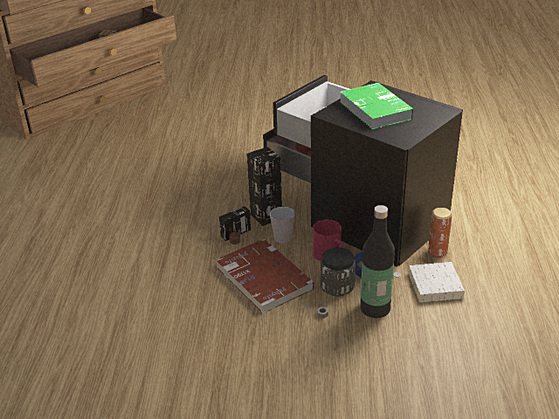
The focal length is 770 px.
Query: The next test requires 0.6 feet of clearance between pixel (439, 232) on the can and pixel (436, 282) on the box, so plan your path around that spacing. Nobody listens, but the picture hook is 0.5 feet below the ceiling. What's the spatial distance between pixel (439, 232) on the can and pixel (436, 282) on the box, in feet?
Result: 0.5 feet
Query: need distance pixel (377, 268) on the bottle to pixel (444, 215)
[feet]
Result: 1 foot
